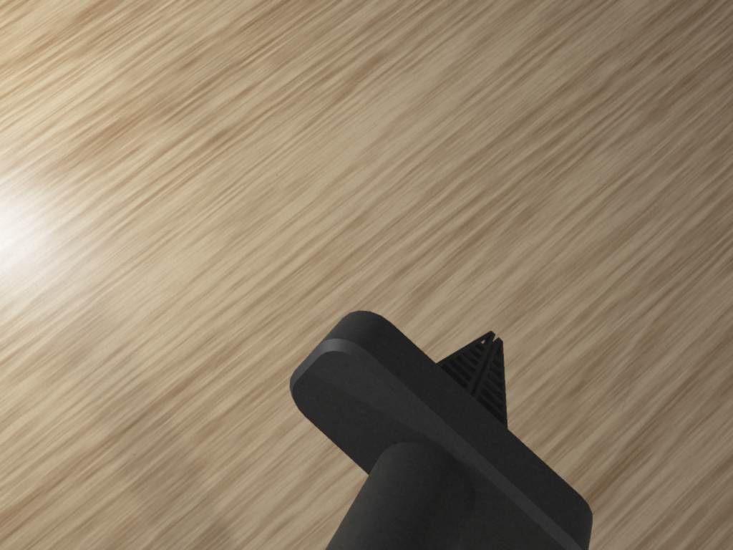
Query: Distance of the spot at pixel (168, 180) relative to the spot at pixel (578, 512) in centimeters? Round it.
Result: 45 centimetres
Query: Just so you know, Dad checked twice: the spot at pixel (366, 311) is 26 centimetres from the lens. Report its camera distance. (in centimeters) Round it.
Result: Depth: 26 centimetres.
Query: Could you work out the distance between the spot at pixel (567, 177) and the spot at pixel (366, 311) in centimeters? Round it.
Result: I get 37 centimetres.
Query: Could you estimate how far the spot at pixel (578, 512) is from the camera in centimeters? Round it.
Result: That's 25 centimetres.
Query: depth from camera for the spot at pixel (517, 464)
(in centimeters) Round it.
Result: 25 centimetres from the camera.
